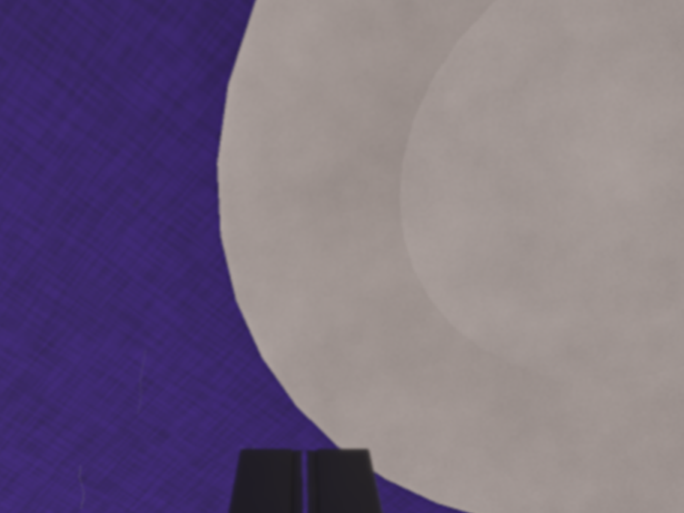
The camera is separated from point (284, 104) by 177 millimetres.
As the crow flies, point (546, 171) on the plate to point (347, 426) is 103 millimetres.
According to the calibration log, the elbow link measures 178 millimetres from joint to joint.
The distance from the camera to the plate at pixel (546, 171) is 203 millimetres.
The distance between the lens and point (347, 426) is 224 millimetres.
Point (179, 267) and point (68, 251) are 37 millimetres apart.
